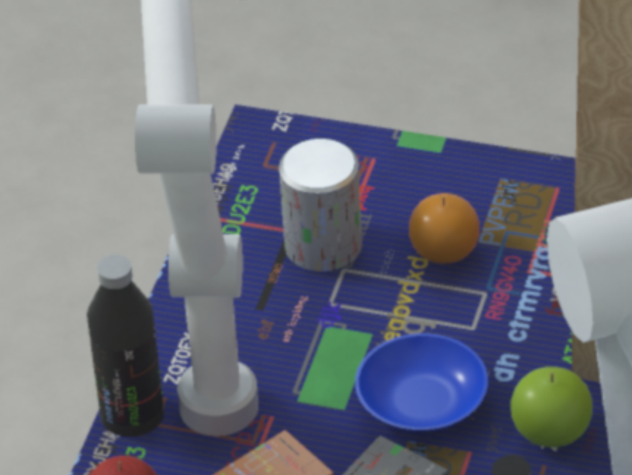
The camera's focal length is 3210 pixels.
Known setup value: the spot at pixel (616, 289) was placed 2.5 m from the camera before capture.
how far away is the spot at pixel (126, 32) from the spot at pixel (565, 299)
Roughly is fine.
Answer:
Around 2.1 m.
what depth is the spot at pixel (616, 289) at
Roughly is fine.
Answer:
2.5 m.
